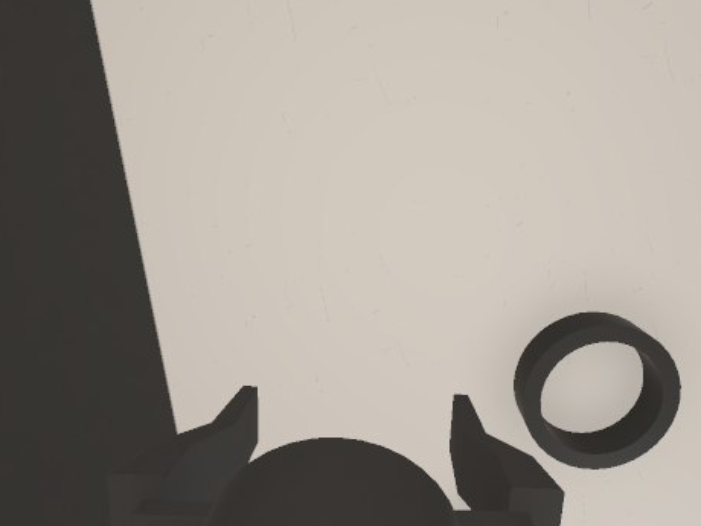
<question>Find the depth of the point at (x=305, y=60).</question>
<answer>27.5 cm.</answer>
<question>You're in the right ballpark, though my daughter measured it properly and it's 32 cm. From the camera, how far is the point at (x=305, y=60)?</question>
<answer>32 cm.</answer>
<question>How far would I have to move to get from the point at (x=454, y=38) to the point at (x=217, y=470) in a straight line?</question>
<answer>28.2 cm.</answer>
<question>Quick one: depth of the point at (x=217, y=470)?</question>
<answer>16.8 cm.</answer>
